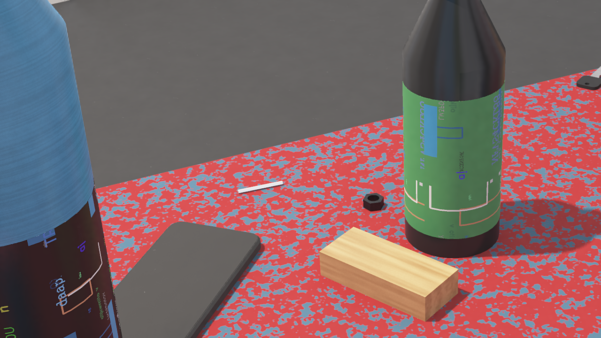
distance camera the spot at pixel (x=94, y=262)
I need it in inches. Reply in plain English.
About 20 inches from the camera.
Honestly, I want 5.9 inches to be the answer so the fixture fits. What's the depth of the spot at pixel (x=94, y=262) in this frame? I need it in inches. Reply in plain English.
I'd estimate 20 inches.
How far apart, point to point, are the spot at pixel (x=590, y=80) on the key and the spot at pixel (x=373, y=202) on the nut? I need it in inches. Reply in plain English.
Close to 10.3 inches.
